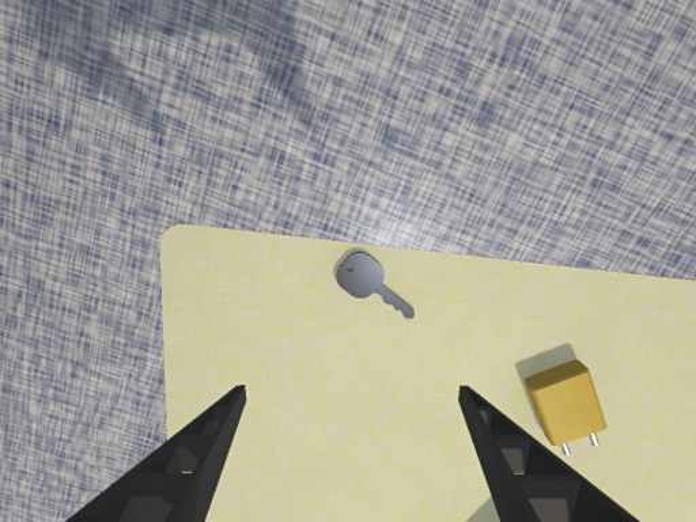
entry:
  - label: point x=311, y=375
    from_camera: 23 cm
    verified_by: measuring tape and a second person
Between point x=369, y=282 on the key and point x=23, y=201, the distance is 19.9 cm.
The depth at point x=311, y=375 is 23 cm.
